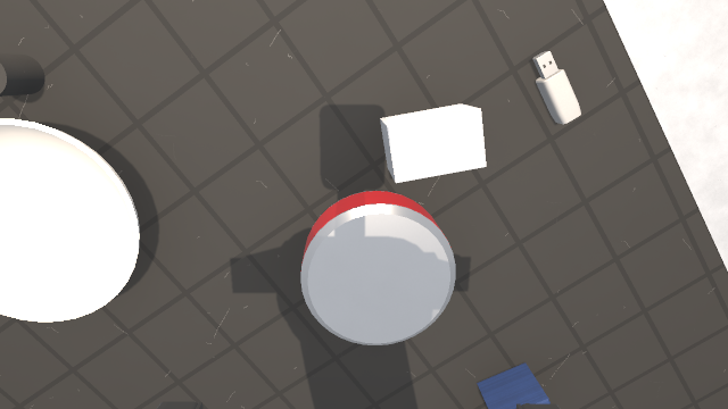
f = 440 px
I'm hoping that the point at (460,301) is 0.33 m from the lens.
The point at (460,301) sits 0.281 m from the camera.
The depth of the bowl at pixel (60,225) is 0.247 m.
